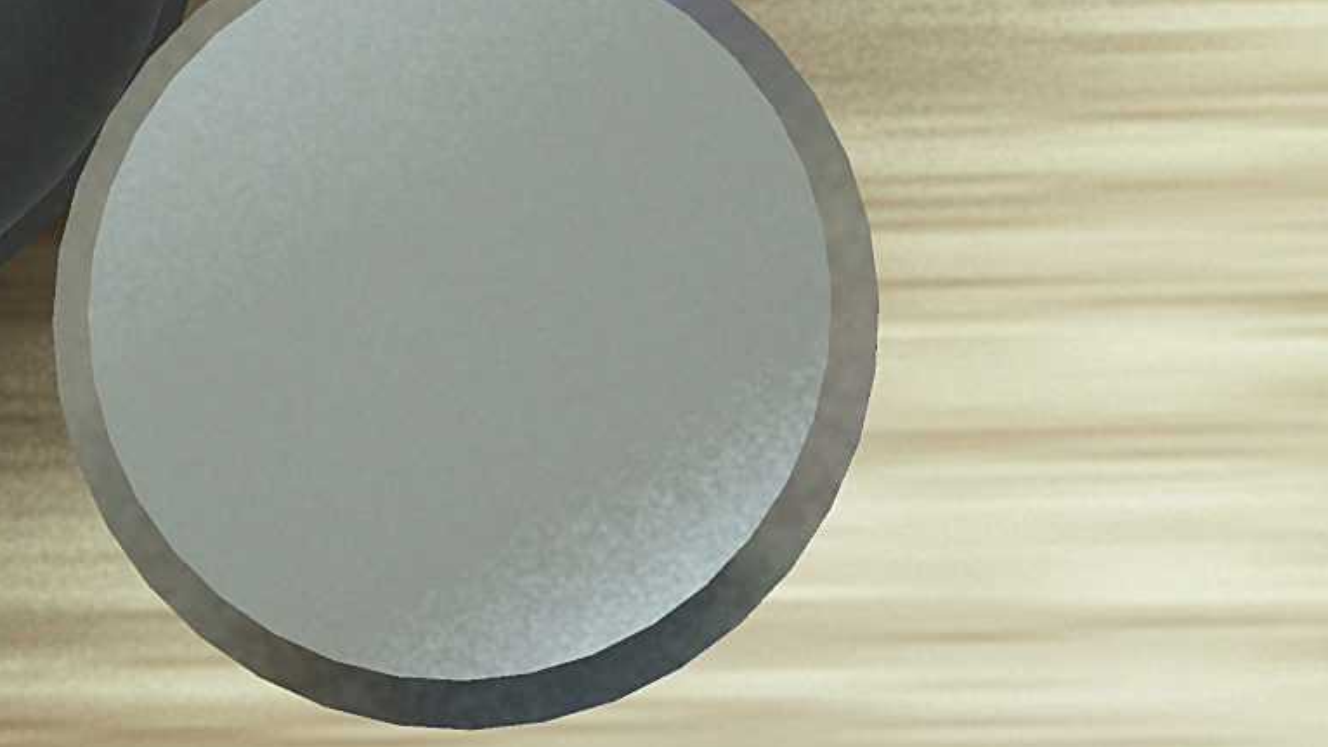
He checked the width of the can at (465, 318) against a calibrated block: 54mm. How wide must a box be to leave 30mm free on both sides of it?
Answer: 114mm.
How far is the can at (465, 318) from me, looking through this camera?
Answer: 135mm.
